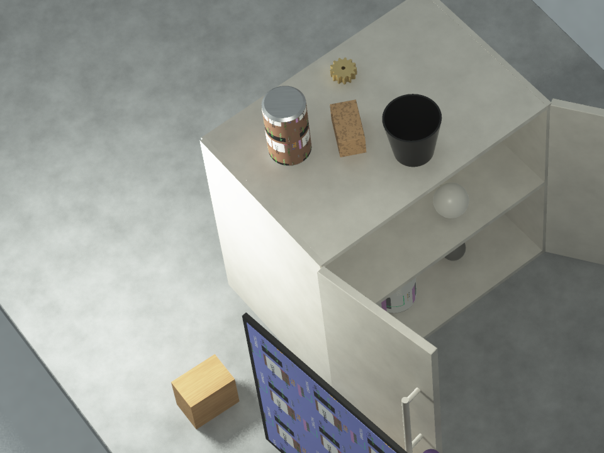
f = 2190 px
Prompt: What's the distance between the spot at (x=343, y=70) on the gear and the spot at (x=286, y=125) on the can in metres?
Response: 0.21 m

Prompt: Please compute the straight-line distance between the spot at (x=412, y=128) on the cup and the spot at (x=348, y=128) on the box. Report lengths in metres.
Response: 0.1 m

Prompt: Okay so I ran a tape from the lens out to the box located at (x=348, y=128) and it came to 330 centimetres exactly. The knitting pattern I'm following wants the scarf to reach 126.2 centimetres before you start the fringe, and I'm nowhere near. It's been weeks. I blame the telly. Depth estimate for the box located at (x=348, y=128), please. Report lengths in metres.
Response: 3.3 m

